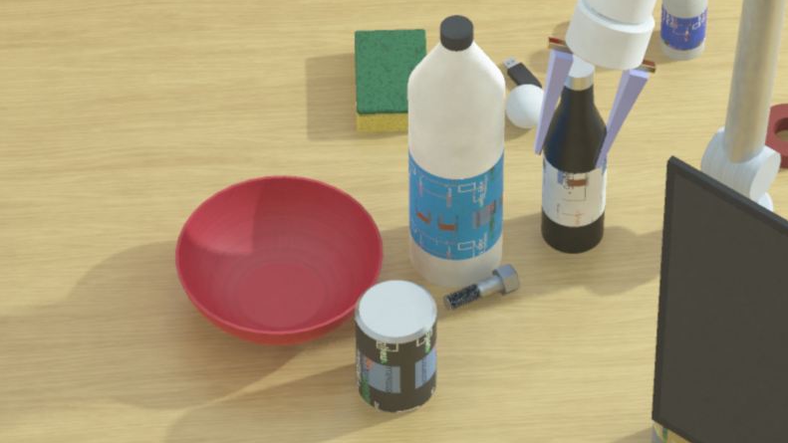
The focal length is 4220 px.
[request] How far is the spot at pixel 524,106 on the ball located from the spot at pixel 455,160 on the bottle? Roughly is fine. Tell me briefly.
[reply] Approximately 25 cm.
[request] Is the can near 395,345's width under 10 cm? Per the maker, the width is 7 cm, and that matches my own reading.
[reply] Yes.
